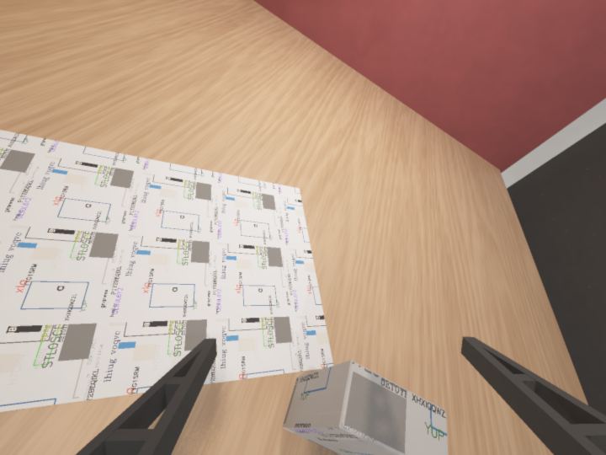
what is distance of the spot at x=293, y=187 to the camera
0.348m.
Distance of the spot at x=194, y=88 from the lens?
0.373m.
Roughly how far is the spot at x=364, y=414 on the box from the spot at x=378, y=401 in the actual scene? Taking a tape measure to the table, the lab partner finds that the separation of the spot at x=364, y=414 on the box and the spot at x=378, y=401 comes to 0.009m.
0.009m.
